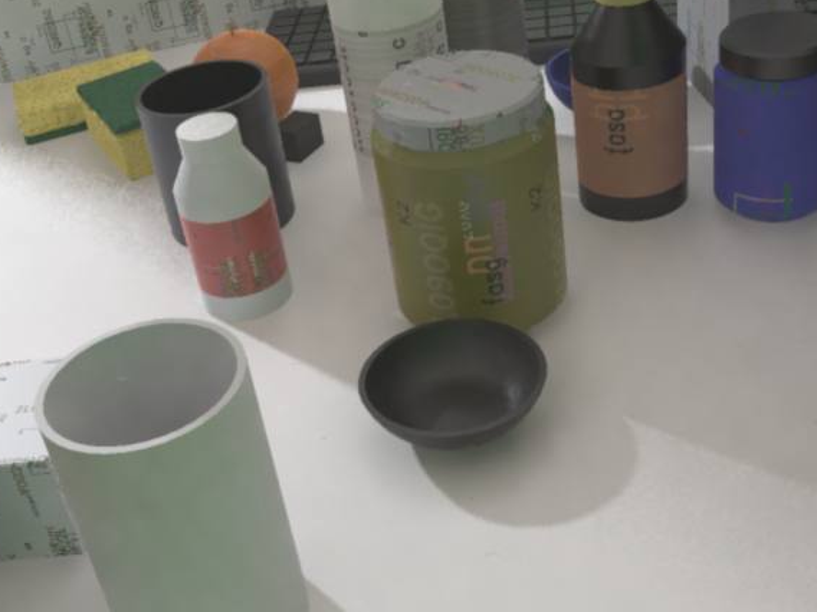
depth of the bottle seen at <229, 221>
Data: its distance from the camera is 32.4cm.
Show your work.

Distance from the camera = 32.4 cm (as stated)
No estimate is needed, so the answer is 32.4 cm.
